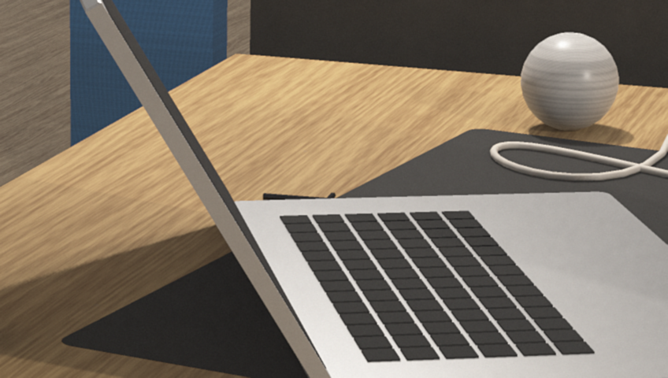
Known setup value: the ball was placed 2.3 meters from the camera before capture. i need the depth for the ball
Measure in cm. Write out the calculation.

Depth = 230.0 cm (as stated)
No estimate is needed, so the answer is 230.0 cm.
